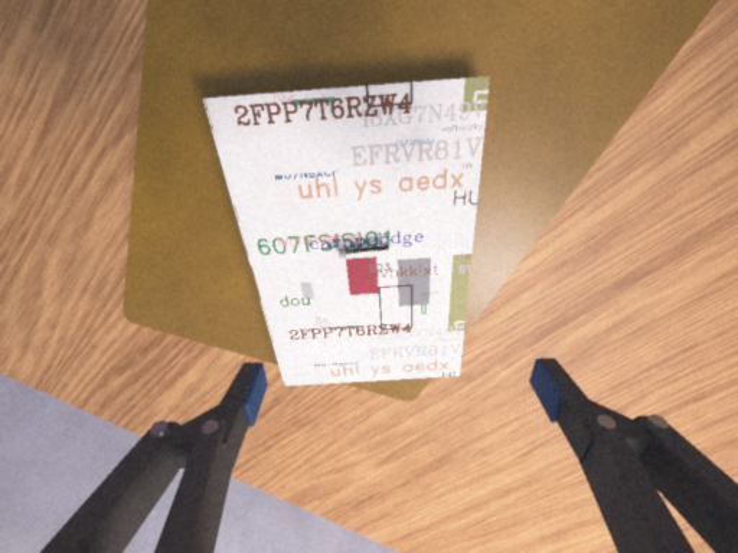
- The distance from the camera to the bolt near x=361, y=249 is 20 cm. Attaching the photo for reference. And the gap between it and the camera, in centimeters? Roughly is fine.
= 20
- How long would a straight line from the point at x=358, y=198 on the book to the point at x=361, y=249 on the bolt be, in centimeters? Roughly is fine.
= 3
